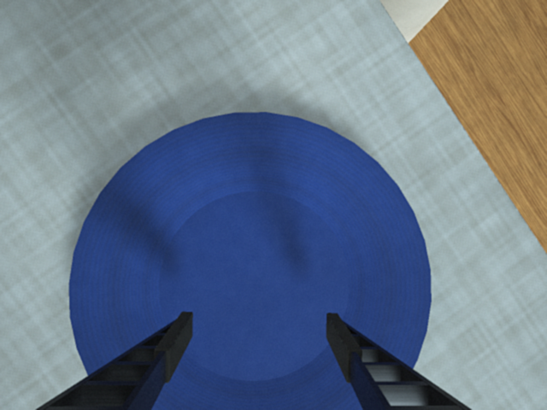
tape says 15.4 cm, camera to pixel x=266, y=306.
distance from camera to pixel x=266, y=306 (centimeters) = 15.4
